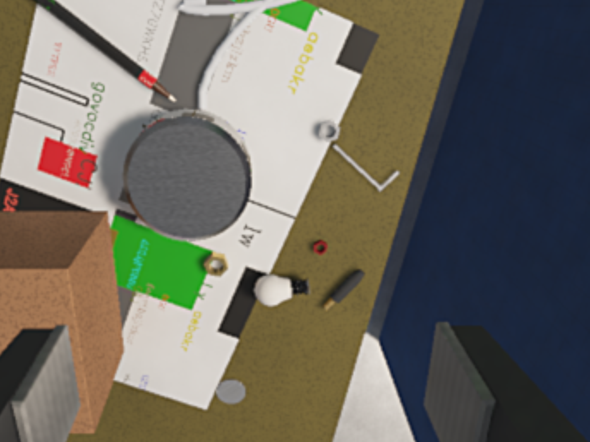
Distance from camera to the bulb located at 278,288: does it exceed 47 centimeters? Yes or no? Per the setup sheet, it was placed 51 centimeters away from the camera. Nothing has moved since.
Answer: Yes
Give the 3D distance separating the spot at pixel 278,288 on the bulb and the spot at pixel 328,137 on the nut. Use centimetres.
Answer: It comes to 14 centimeters.
